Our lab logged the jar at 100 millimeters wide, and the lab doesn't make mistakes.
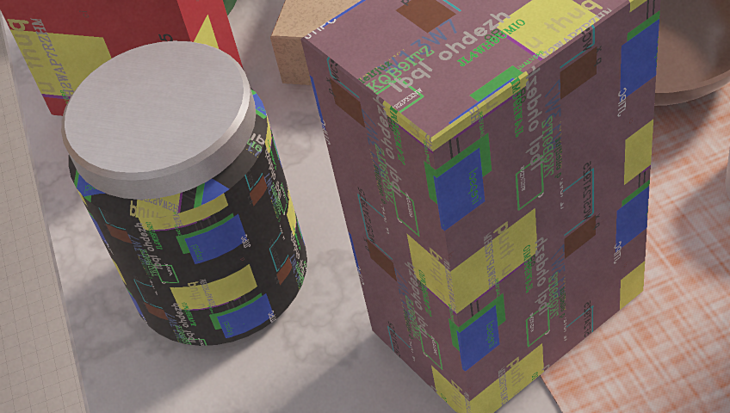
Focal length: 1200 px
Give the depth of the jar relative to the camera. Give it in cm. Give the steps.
Physical span = 10.0 cm (your figure)
Edges: (101, 236), (276, 149)
Span in the image = √((276 − 101)² + (236 − 149)²) = 195 px
Depth = focal length × physical span / span in the image = 1200 × 10.0 / 195 = 61.5 cm
